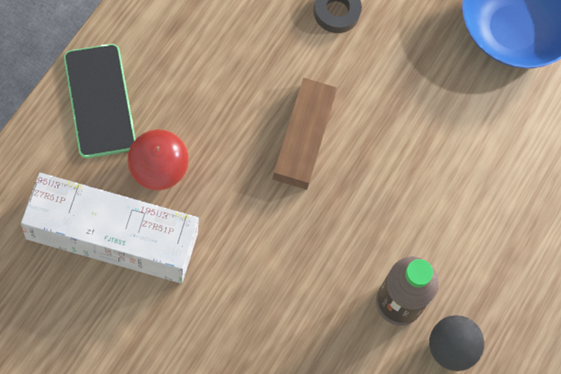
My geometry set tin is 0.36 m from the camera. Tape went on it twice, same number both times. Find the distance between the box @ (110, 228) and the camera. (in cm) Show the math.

Actual size ≈ 8.3 cm
Endpoints: (100, 259), (118, 194)
Size in the image = √((118 - 100)² + (259 - 194)²) = 67 px
Focal length ≈ 1320 px
Distance = focal length · actual size / size in the image = 1320 · 8.3 / 67 = 163.5 cm
